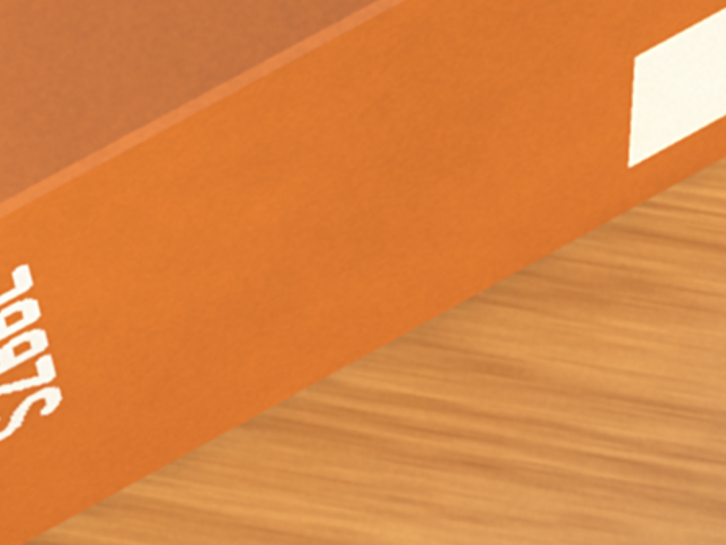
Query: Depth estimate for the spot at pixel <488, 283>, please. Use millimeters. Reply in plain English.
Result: Looks like 426 millimeters.
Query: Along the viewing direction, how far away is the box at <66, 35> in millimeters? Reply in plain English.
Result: Close to 360 millimeters.
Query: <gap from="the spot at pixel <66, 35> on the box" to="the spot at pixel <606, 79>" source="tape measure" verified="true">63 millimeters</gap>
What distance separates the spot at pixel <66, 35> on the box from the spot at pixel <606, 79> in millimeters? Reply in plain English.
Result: No need to estimate: it's 63 millimeters.
